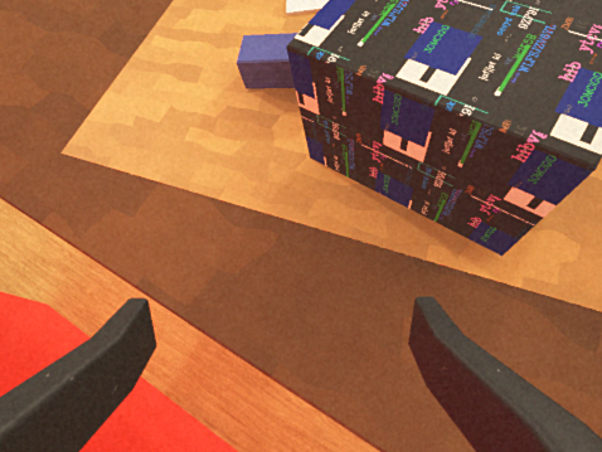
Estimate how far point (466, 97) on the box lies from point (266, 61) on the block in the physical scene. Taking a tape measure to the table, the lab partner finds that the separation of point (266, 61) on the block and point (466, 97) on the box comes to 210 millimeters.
210 millimeters

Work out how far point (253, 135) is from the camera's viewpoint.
341 millimeters

